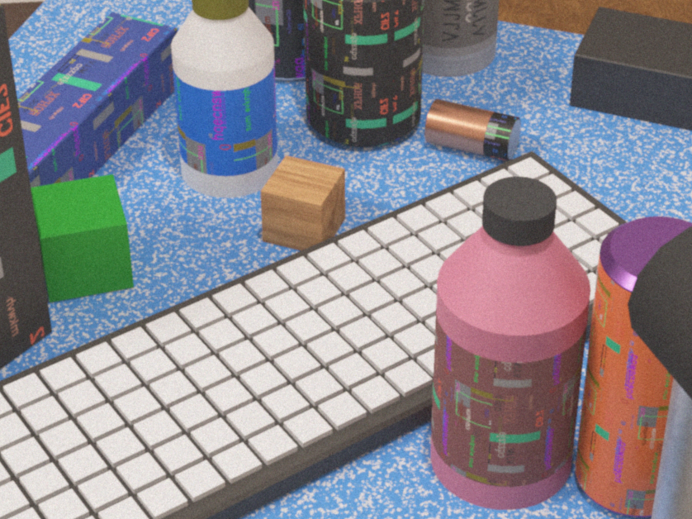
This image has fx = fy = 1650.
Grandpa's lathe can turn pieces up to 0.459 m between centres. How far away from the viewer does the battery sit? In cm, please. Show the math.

Real span ≈ 5.4 cm
Edges: (426, 119), (518, 140)
Apparent span = √((518 - 426)² + (140 - 119)²) = 94 px
Distance from the camera = focal length · real span / apparent span = 1650 · 5.4 / 94 = 94.8 cm
